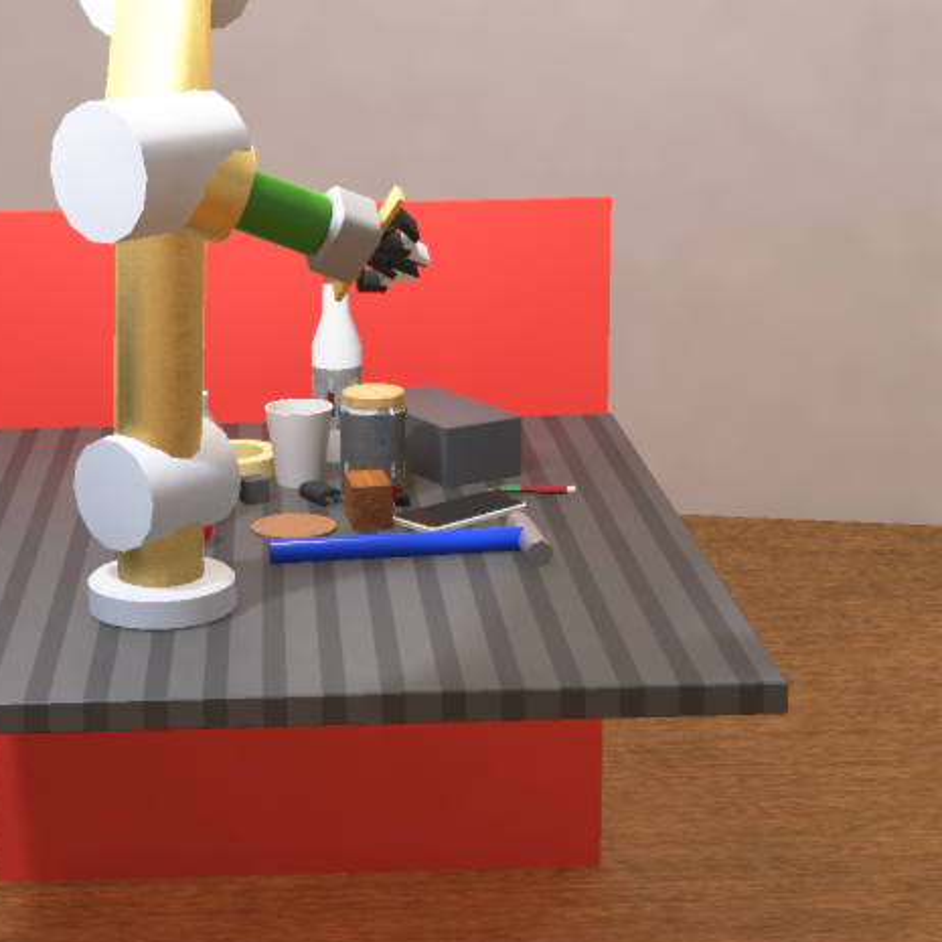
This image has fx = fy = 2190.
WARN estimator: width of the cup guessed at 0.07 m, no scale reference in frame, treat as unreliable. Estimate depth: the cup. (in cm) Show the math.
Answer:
Real size: about 6.3 cm
Endpoints: (272, 443), (327, 443)
Size in pixels = 327 - 272 = 55 px
Distance from the camera = focal length * real size / size in pixels = 2190 * 6.3 / 55 = 250.9 cm
